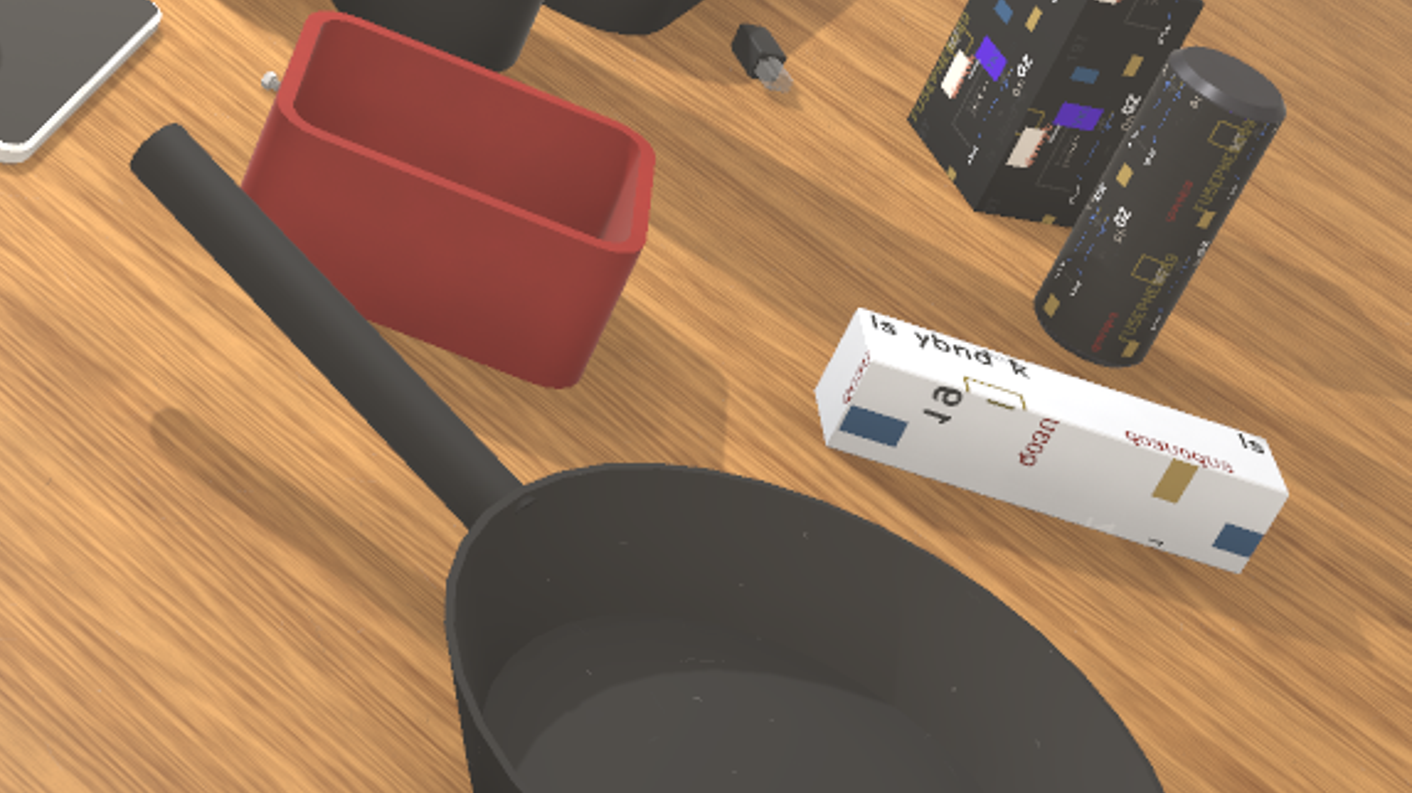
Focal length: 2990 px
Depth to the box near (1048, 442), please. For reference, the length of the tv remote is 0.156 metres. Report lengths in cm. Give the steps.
Real size ≈ 18.2 cm
Edge pixels: (827, 371), (1275, 516)
Size in the image = sqrt((1275 - 827)^2 + (516 - 371)^2) = 471 px
Distance from the camera = focal length * real size / size in the image = 2990 * 18.2 / 471 = 115.5 cm
